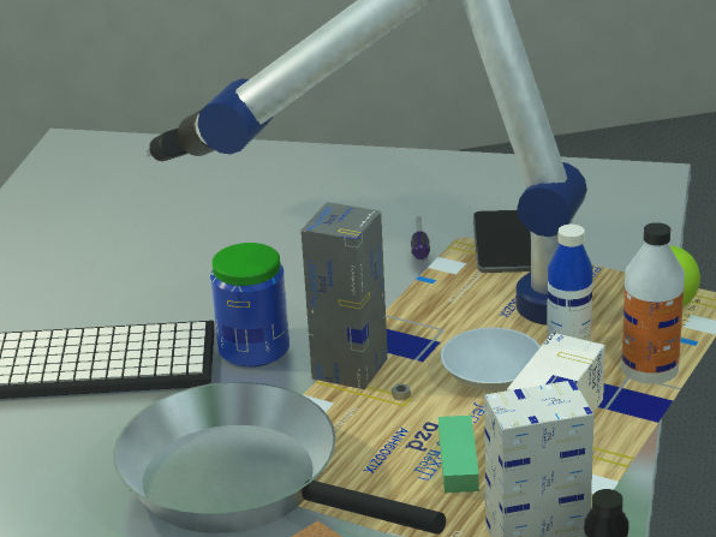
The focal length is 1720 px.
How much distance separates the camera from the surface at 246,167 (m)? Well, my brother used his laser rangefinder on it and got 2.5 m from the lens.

2.5

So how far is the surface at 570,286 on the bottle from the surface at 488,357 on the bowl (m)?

0.14

